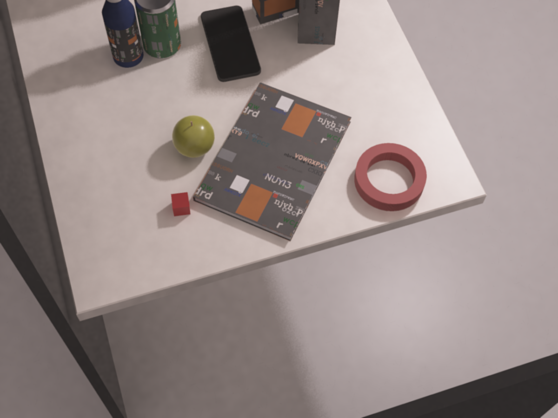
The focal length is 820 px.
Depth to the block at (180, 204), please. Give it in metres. 1.25m.
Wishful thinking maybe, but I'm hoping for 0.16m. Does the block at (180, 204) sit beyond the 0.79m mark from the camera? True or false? True.
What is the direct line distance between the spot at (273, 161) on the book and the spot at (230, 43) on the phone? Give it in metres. 0.25m.
